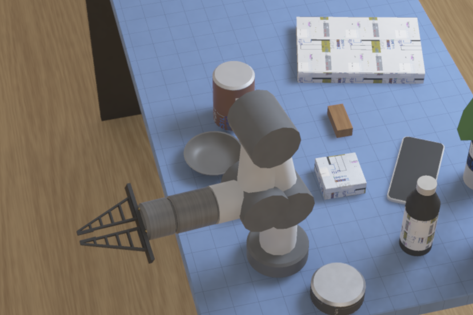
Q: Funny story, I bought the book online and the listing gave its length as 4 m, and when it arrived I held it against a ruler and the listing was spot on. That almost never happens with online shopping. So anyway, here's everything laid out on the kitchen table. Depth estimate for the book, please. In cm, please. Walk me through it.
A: 4 m can't be right, so I'll go by the picture.
Real size ≈ 23.5 cm
Edges: (296, 49), (421, 50)
Size in pixels = √((421 − 296)² + (50 − 49)²) = 125 px
Focal length ≈ 1110 px
Distance from the camera = focal length × real size ÷ size in pixels = 1110 × 23.5 ÷ 125 = 208.7 cm
